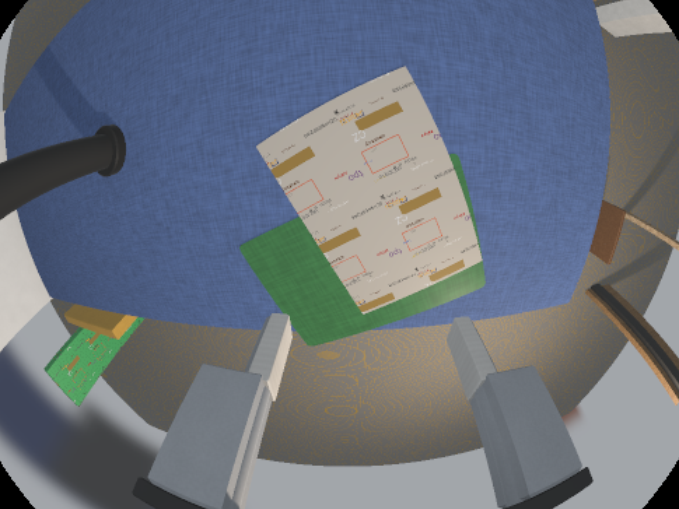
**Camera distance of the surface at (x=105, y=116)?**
roughly 24.2 centimeters

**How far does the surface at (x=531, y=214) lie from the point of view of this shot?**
roughly 30.4 centimeters

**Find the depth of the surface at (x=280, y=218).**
roughly 32.5 centimeters

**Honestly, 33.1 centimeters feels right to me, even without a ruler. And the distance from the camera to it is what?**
roughly 32.5 centimeters

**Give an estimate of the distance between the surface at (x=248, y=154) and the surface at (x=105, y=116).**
roughly 30.8 centimeters

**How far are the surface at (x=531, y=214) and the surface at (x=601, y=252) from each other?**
roughly 147.2 centimeters

